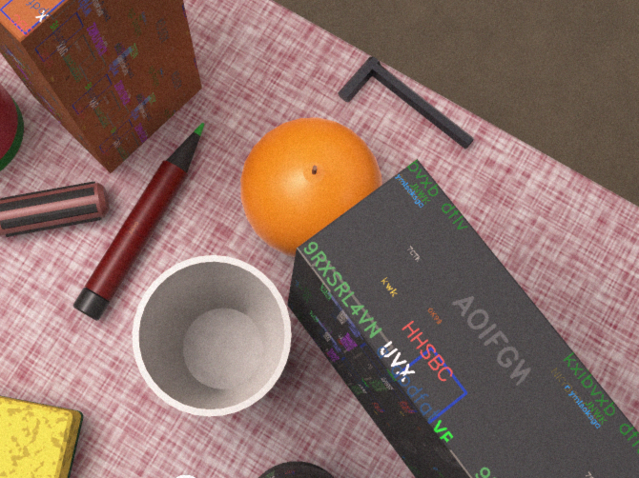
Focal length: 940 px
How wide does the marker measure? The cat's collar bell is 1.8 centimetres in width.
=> ~1.7 centimetres
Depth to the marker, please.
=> ~54 centimetres
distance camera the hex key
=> ~57.2 centimetres
